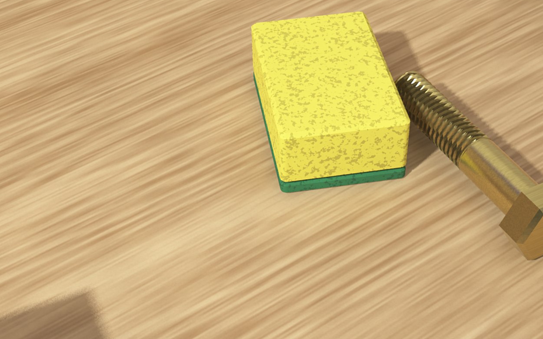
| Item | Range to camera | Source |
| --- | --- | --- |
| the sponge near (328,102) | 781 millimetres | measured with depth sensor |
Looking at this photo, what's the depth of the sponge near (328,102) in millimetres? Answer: The sponge near (328,102) is at a depth of 781 millimetres.
